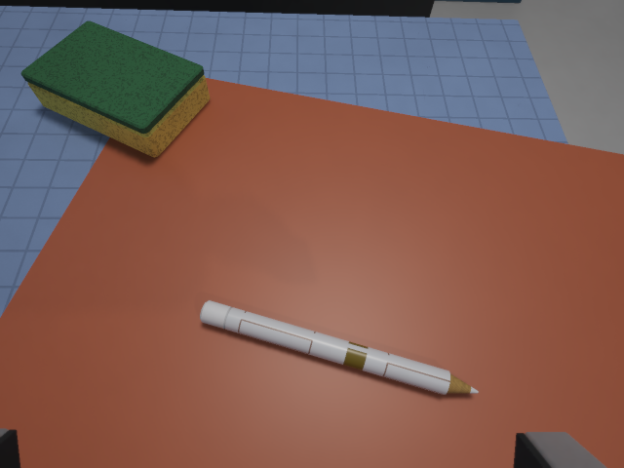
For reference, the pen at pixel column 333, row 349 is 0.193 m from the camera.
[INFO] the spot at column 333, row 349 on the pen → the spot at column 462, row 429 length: 0.068 m.
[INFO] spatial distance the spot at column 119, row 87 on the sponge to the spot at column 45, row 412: 0.178 m.
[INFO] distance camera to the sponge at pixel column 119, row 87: 0.247 m.
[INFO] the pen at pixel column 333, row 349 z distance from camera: 0.193 m.
